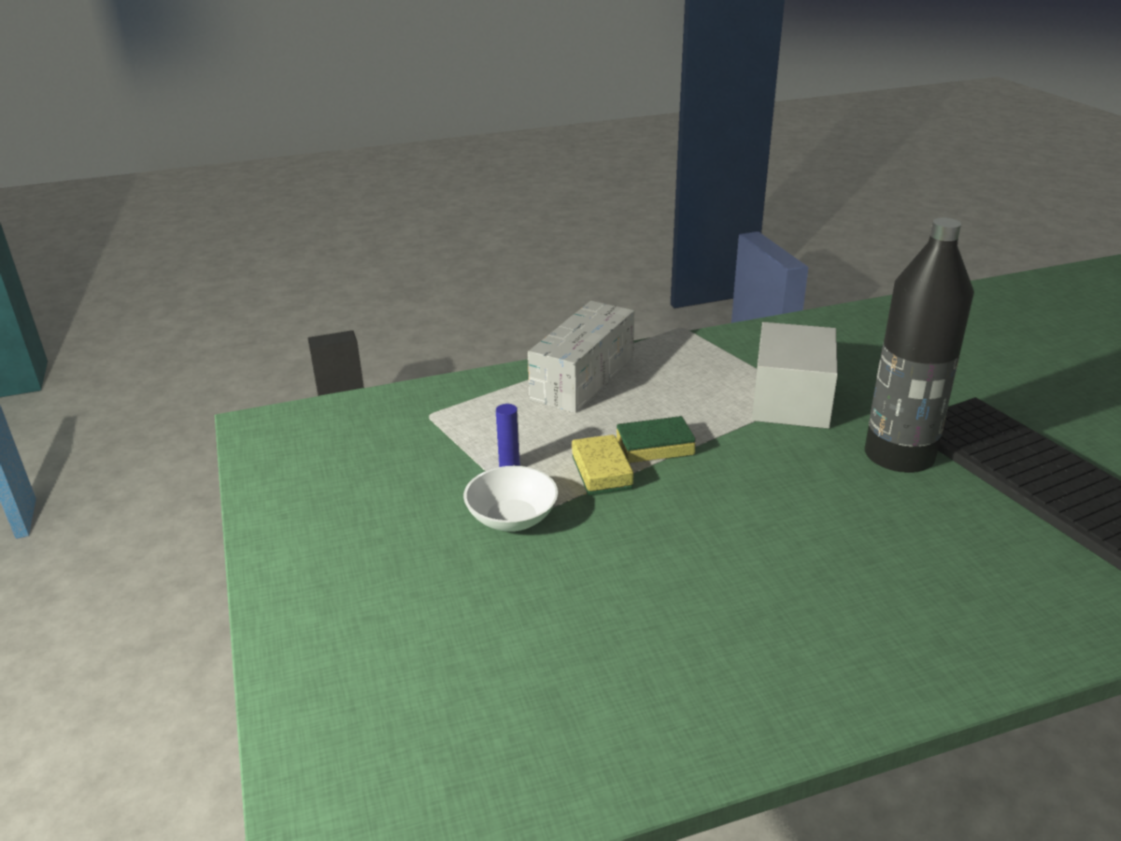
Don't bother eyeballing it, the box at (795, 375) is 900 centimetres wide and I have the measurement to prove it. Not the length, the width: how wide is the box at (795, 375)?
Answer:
About 10.1 centimetres, going by the photo. Is 900 centimetres a typo?
